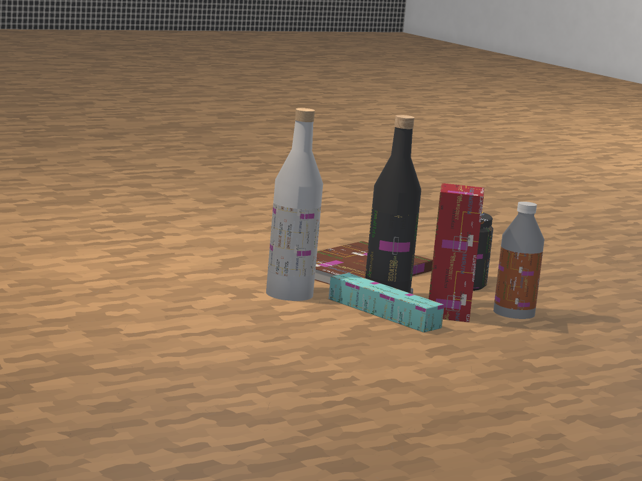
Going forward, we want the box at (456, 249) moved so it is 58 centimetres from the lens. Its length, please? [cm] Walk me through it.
Distance ≈ 239.5 cm
Opposite edges: (447, 320), (462, 185)
Apparent span = √((462 - 447)² + (320 - 185)²) = 136 px
Focal length ≈ 1530 px
Physical span = distance × apparent span / focal length = 239.5 × 136 / 1530 = 21.3 cm
